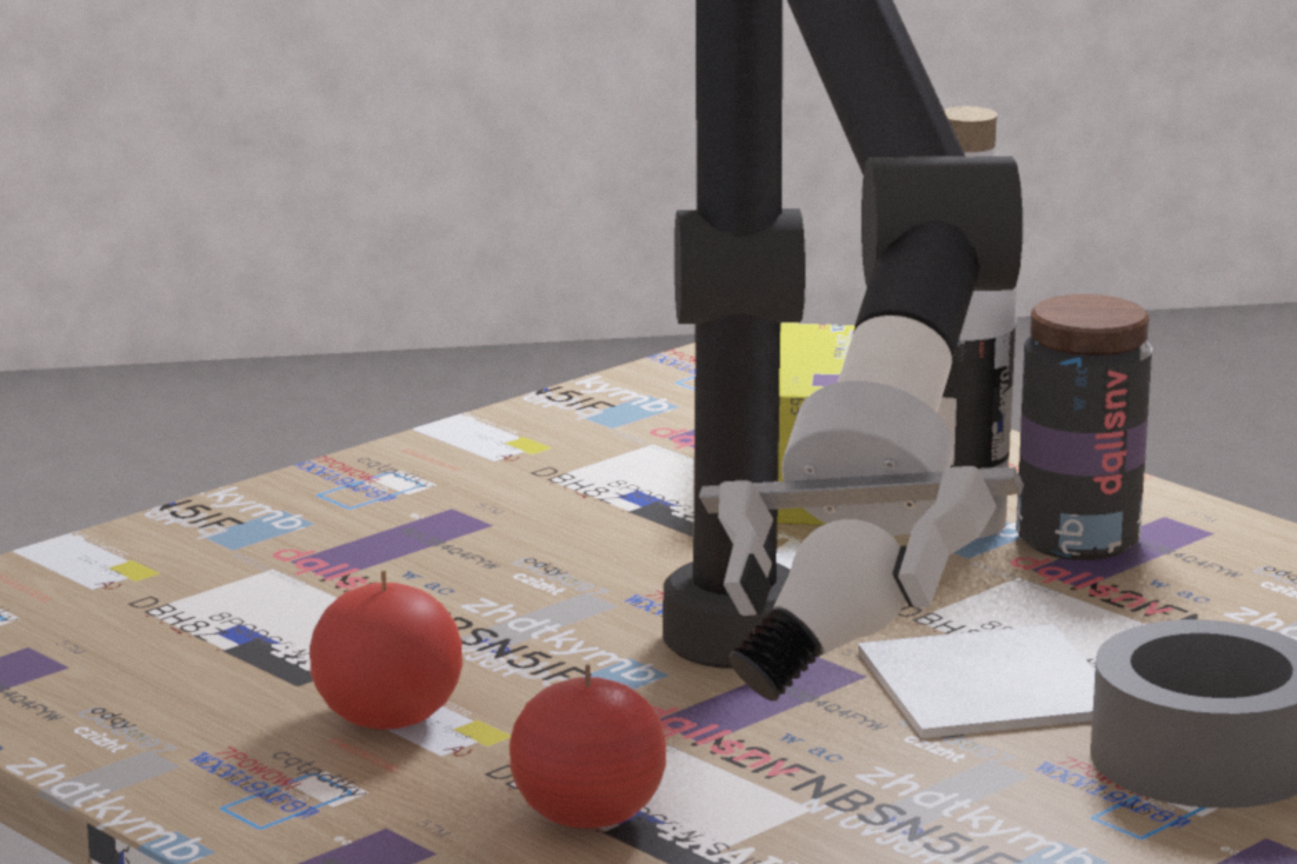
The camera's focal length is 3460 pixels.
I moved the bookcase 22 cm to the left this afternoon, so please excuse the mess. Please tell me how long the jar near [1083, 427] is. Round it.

about 14 cm

